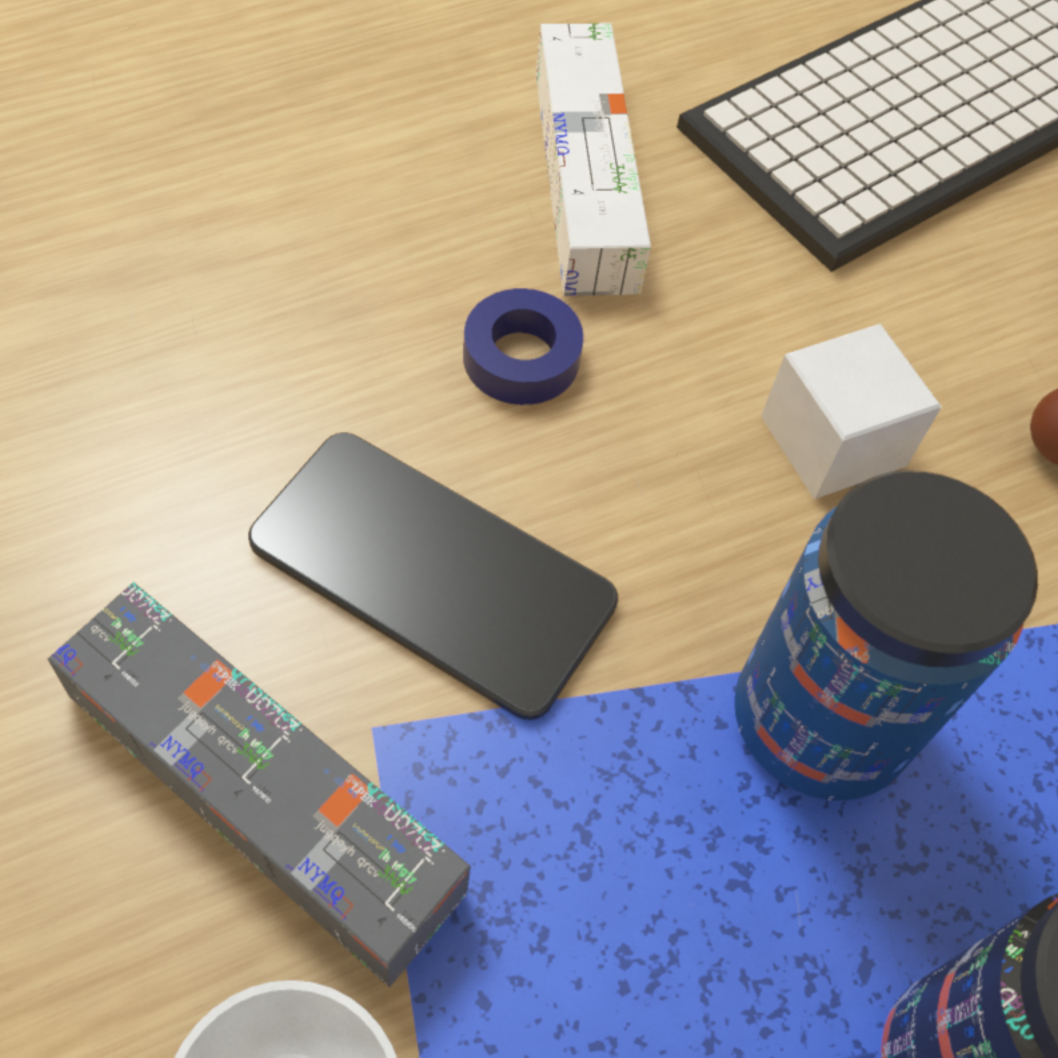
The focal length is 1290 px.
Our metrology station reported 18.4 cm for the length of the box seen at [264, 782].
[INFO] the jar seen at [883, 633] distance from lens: 41.5 cm
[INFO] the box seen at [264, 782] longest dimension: 18.4 cm
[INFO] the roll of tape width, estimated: 5.8 cm
